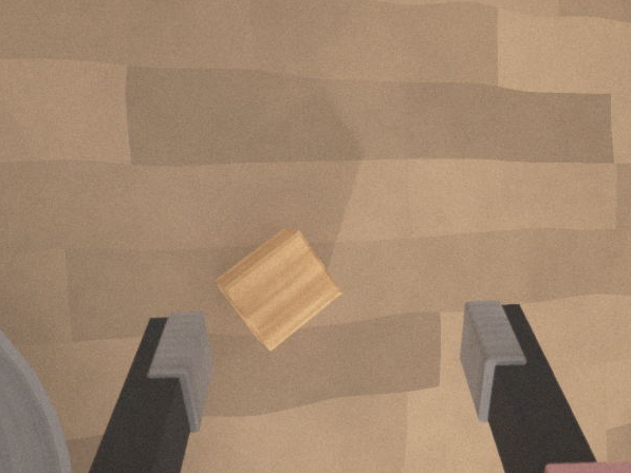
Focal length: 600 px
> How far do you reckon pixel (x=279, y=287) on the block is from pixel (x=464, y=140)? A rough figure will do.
approx. 12cm
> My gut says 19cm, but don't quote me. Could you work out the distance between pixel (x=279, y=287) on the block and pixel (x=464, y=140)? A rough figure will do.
approx. 12cm
